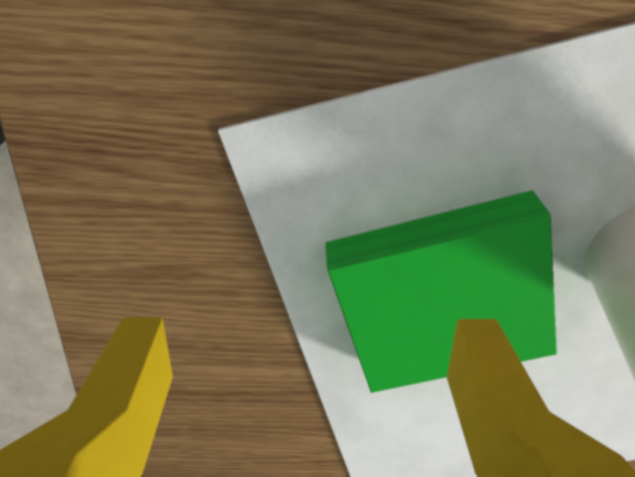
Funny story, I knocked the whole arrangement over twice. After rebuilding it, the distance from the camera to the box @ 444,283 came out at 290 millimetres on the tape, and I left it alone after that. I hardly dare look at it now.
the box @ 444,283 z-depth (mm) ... 290
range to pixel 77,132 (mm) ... 268
